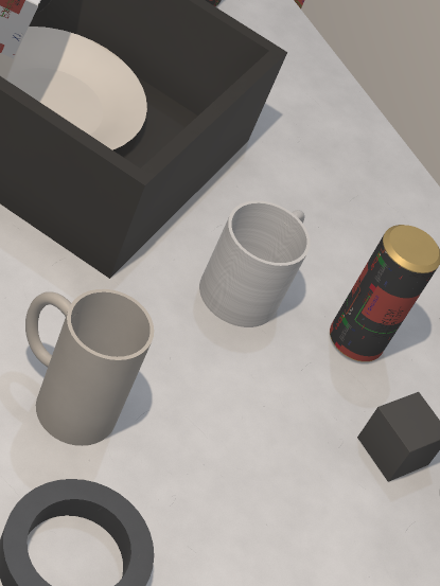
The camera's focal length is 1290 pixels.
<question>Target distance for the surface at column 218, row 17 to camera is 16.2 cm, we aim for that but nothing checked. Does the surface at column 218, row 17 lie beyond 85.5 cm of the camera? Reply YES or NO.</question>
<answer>YES</answer>
